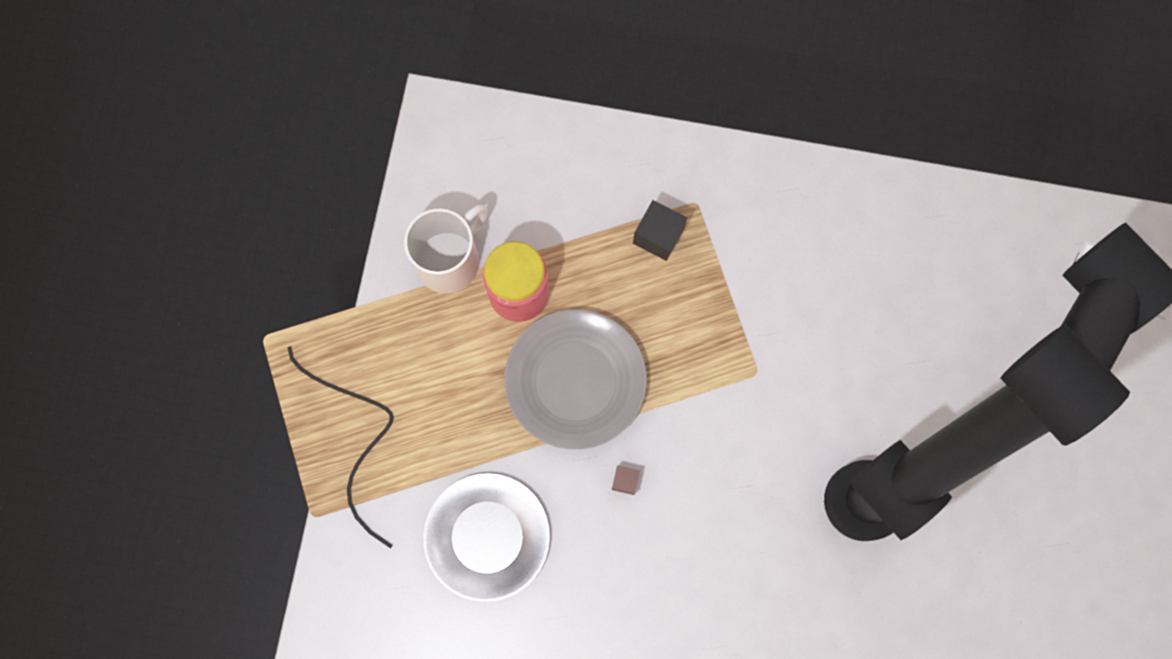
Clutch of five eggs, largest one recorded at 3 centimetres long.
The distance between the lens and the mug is 153 centimetres.
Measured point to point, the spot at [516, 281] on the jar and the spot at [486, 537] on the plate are 31 centimetres apart.
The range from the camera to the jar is 141 centimetres.
